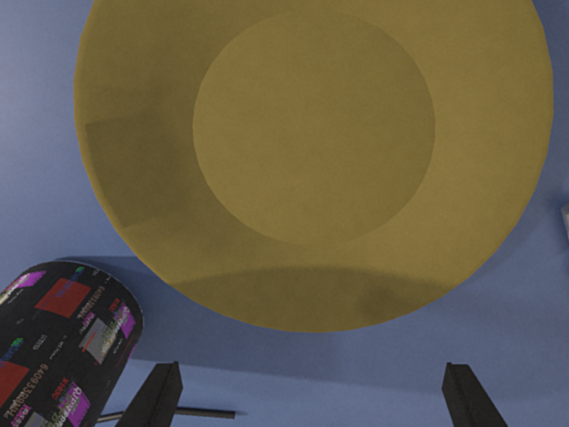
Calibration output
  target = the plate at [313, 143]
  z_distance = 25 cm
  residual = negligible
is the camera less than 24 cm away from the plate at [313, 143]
no
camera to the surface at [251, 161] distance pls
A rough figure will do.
around 26 cm
